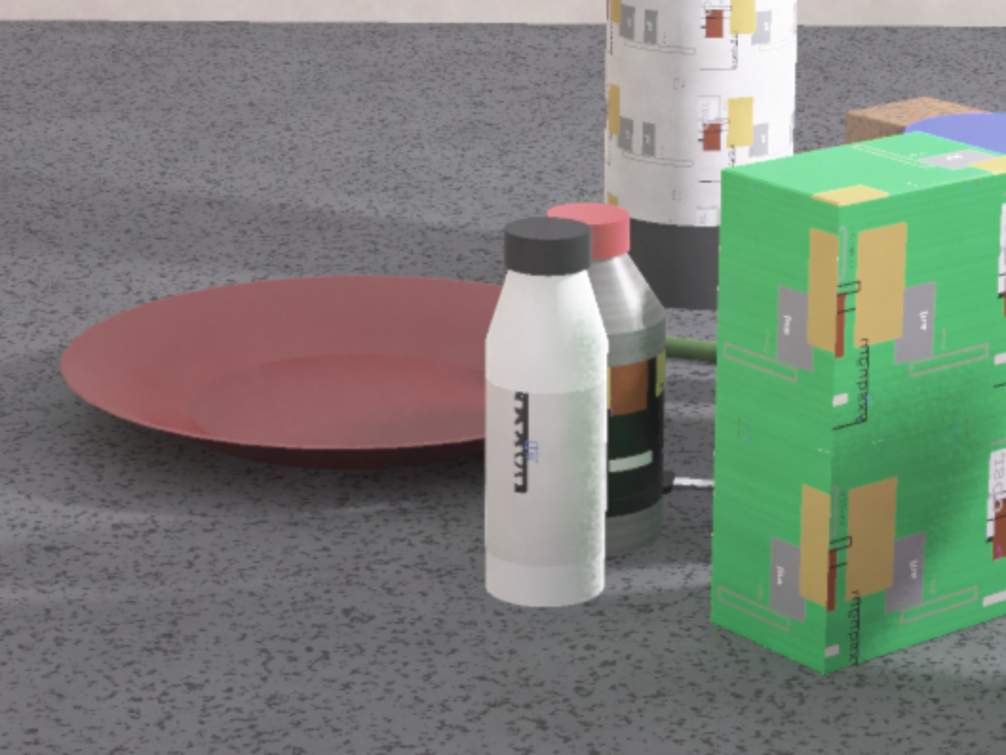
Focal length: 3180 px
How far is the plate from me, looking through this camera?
1.35 m
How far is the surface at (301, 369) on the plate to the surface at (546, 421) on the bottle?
0.285 m
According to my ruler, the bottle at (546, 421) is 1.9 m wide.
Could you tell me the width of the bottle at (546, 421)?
It looks closer to 0.041 m, so I'd double-check that 1.9 m.
